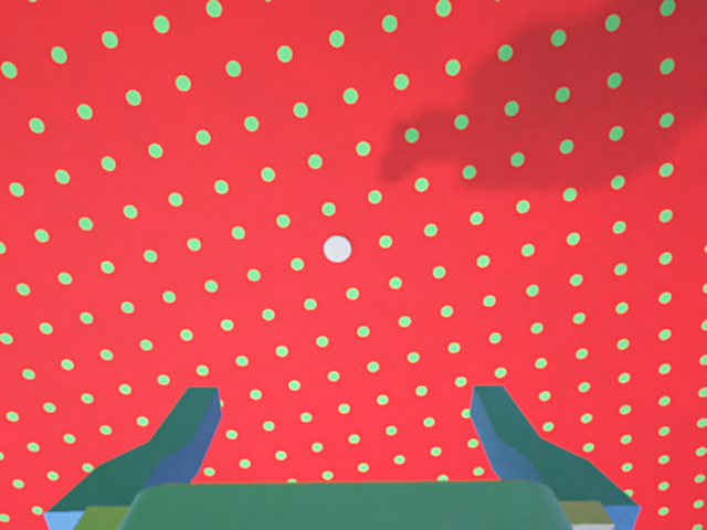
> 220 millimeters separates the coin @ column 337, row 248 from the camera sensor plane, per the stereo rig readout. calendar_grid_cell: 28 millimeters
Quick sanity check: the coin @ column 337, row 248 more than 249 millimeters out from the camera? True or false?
False.
